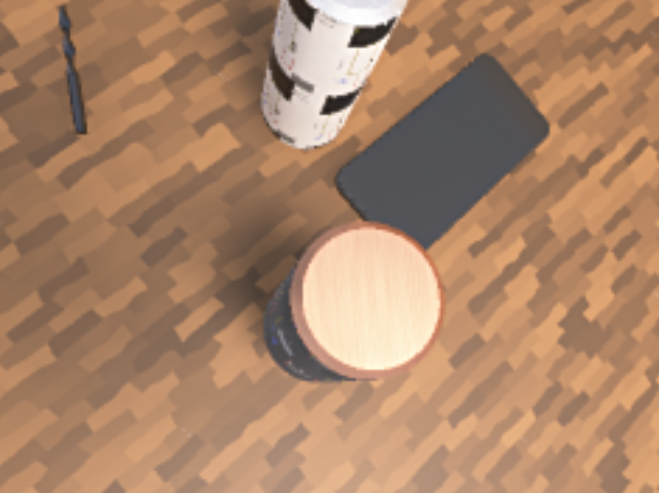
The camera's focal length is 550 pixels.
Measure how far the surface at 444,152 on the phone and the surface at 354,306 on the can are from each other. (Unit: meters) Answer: About 0.192 m.
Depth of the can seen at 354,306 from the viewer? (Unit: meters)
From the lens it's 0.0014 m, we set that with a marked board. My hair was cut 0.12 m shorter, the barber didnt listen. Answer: I think there's been a mix-up: it looks like 0.22 m, not 0.0014 m.
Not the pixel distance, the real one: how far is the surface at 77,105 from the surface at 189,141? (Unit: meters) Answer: About 0.063 m.
